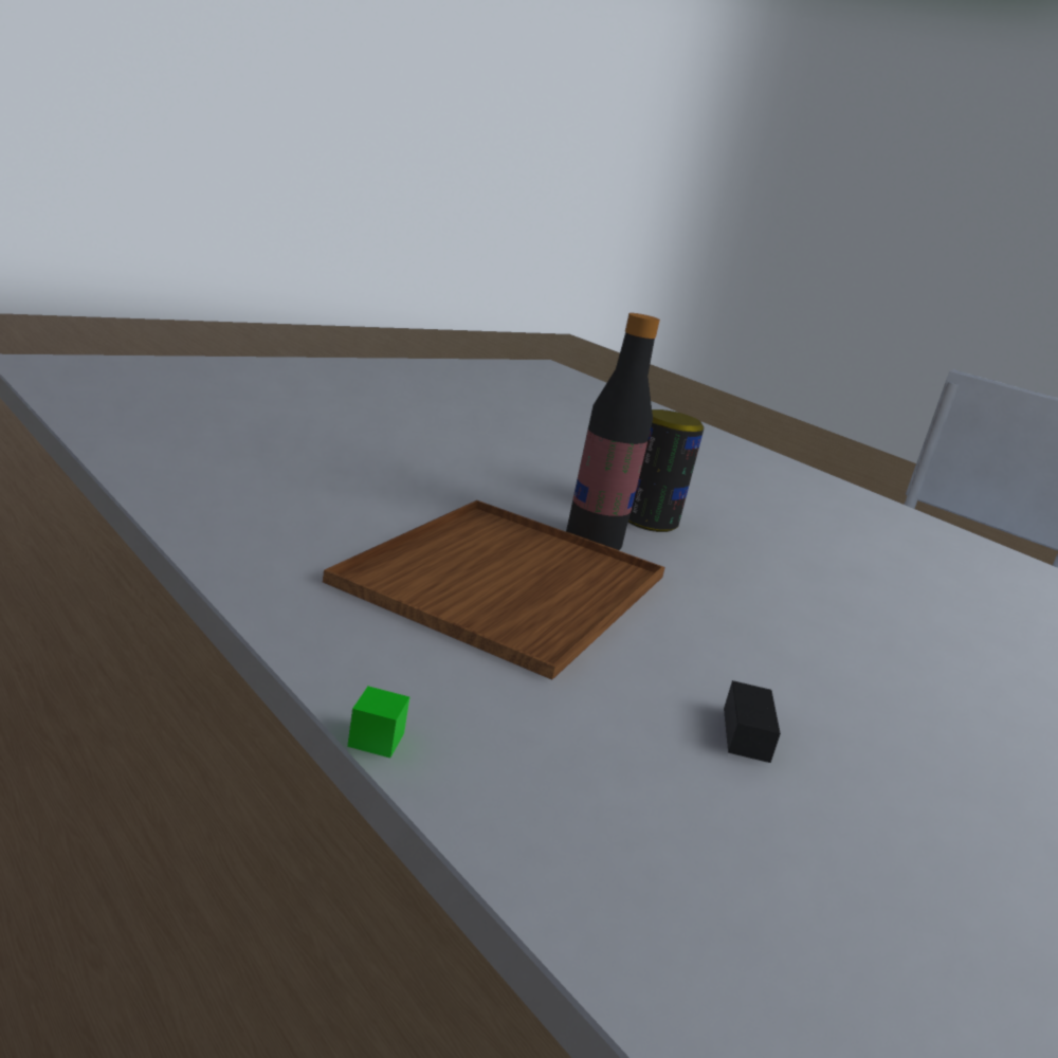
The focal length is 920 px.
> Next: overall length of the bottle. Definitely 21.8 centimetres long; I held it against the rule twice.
21.8 centimetres
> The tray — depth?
around 78.7 centimetres
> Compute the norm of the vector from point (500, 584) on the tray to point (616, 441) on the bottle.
around 18.3 centimetres
